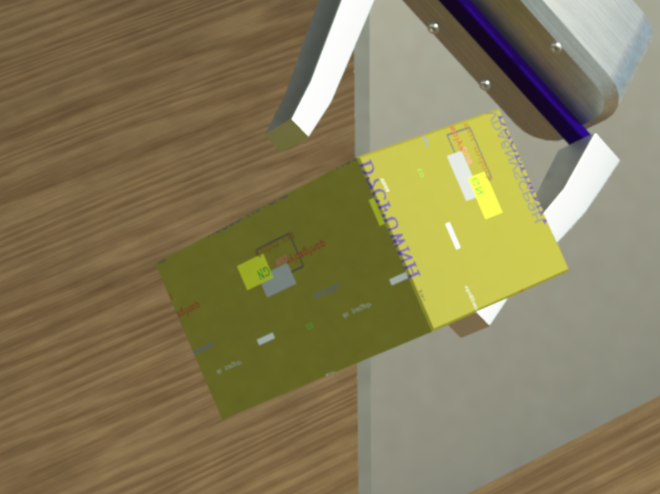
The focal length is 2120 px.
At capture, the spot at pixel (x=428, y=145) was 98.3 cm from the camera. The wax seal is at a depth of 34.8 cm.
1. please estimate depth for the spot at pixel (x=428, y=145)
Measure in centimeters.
98.3 cm.
